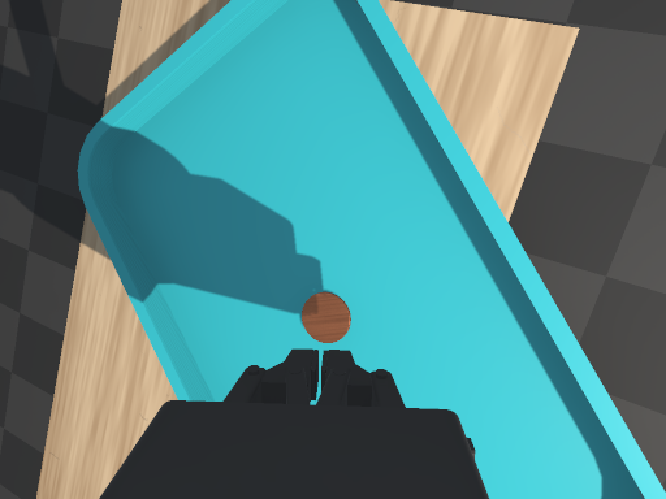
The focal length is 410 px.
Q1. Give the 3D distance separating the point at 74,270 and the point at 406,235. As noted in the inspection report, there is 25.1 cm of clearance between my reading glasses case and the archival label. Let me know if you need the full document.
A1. roughly 21.6 cm

